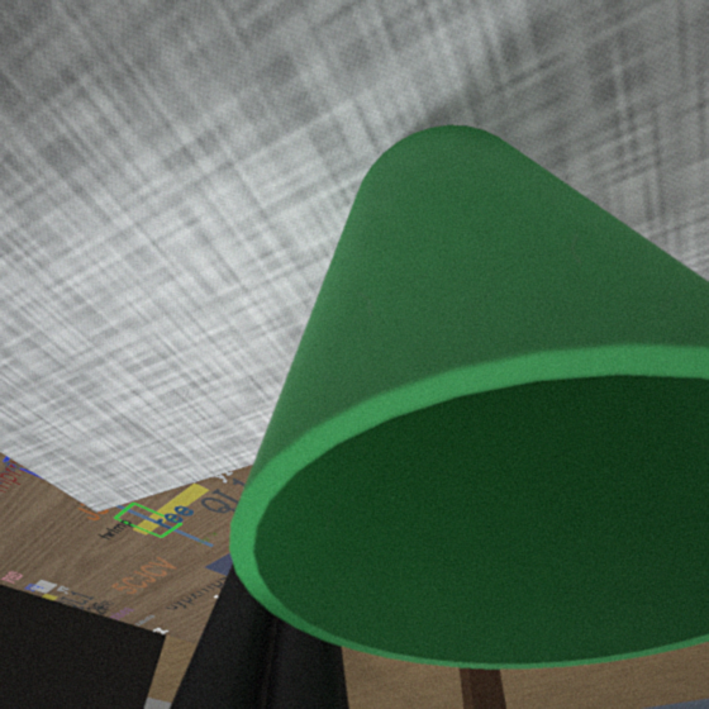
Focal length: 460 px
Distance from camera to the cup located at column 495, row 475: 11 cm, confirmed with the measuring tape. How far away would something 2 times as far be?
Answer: 22 cm
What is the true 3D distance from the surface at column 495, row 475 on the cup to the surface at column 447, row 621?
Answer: ~3.5 cm
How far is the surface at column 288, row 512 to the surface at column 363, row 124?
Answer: ~10.4 cm
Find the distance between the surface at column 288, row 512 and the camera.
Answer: ~7.5 cm
